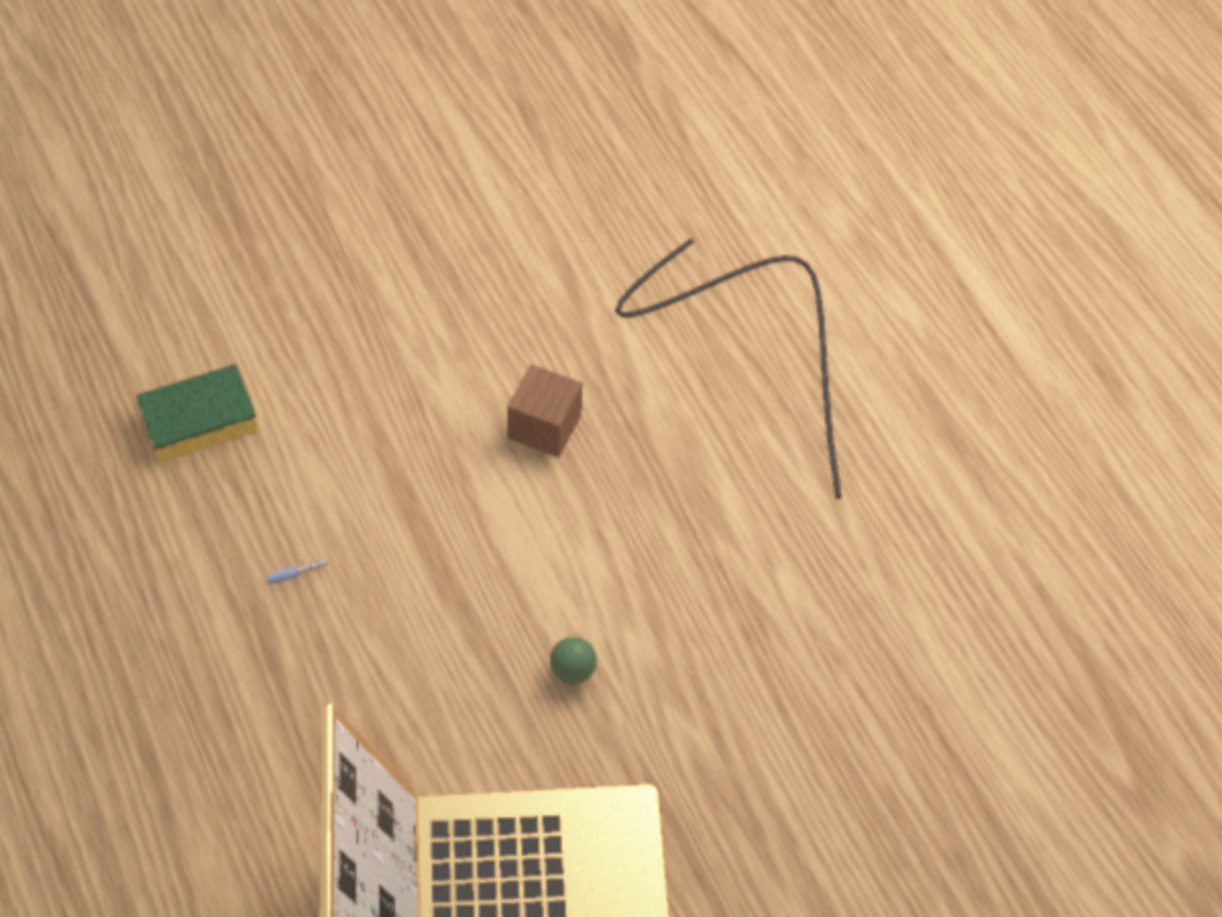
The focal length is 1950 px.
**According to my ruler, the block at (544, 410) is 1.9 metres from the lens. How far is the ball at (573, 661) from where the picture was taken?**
1.77 metres

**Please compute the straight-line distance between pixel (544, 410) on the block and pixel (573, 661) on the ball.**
0.27 metres

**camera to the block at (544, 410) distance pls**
1.9 metres

